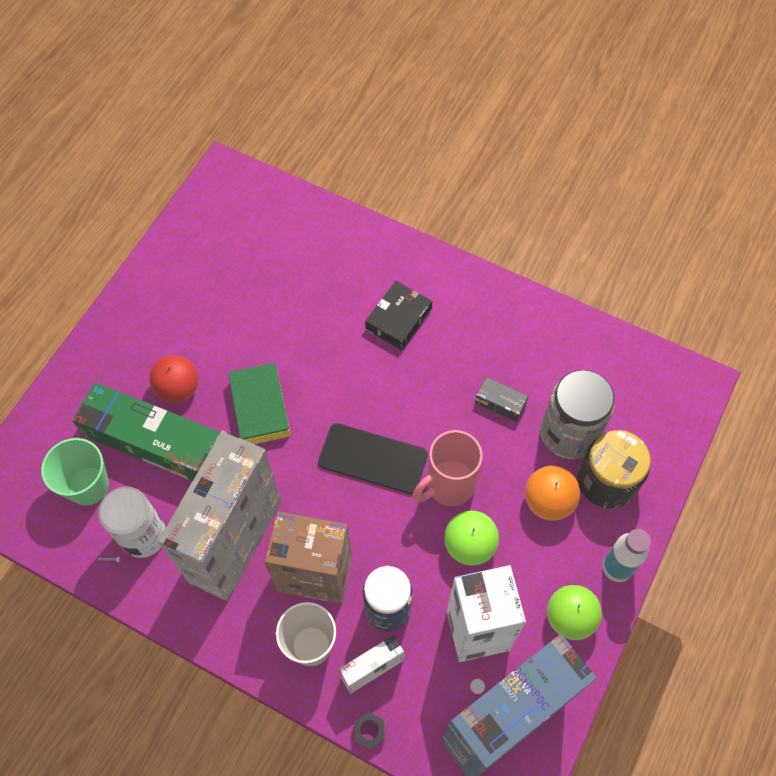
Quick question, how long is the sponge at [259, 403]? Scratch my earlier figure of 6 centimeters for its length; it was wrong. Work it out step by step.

Distance: about 147.3 cm
Opposite edges: (251, 367), (266, 441)
Apparent size = sqrt((266 - 251)^2 + (441 - 367)^2) = 76 px
Focal length: about 990 px
Actual size = distance * apparent size / focal length = 147.3 * 76 / 990 = 11.3 cm
